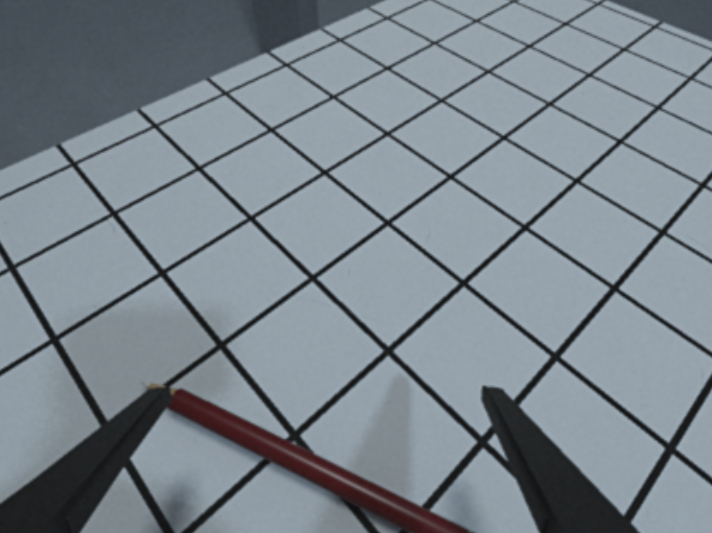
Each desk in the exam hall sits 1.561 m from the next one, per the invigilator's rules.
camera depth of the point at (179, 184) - 0.2 m
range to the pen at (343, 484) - 0.123 m
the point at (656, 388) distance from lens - 0.146 m
